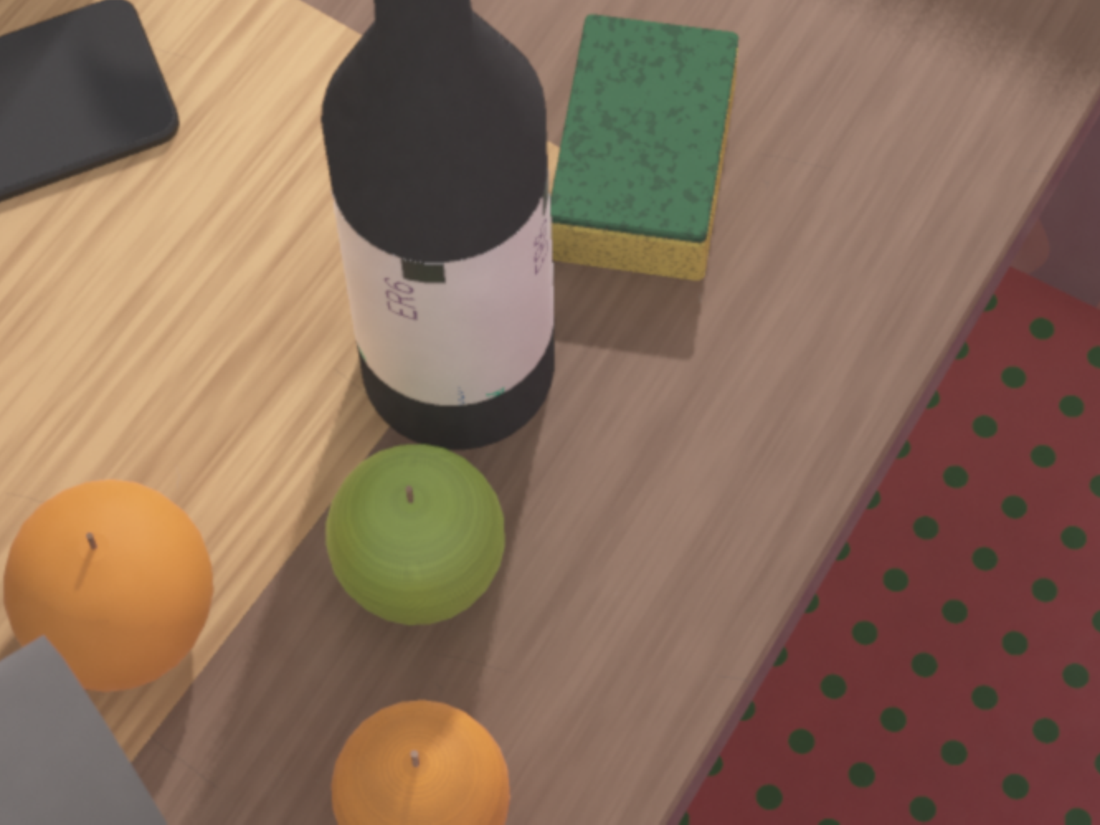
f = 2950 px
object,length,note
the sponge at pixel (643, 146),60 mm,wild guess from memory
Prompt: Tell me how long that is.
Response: 100 mm

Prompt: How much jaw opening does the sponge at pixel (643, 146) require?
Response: 62 mm

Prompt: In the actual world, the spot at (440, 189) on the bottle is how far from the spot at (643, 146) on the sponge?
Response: 204 mm

